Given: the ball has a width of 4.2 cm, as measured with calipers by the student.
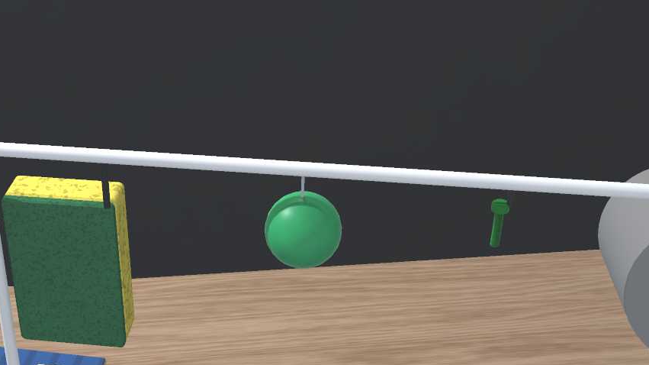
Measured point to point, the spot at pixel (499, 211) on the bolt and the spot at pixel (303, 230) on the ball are 10.6 cm apart.
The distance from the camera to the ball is 59 cm.
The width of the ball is 4.2 cm.
